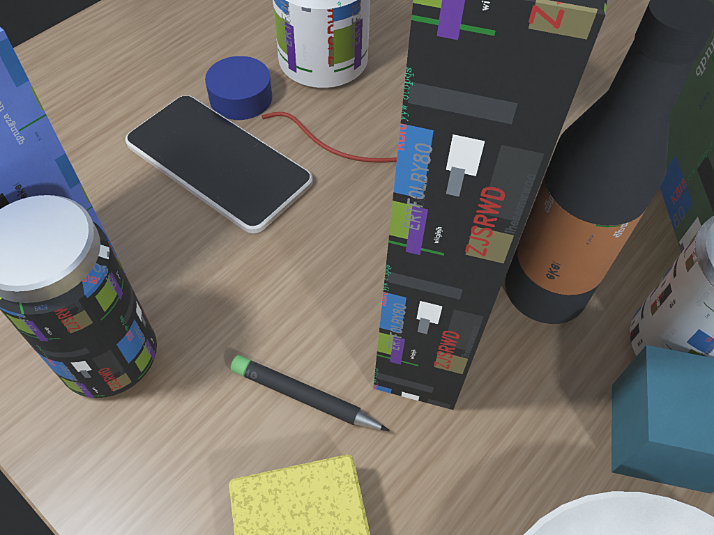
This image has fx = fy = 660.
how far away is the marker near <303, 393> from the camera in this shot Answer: Its depth is about 42 centimeters.
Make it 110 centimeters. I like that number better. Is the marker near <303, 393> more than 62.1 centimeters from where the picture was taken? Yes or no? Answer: No.
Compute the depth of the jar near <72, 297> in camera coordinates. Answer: It's 33.4 centimeters away.
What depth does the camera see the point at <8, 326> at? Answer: The camera is 45.5 centimeters from the point at <8, 326>.
